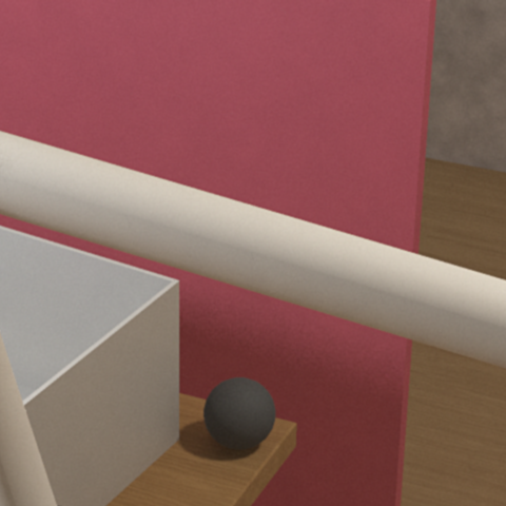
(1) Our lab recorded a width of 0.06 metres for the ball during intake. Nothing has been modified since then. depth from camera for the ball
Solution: 1.73 metres
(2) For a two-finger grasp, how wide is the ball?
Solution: 0.06 metres
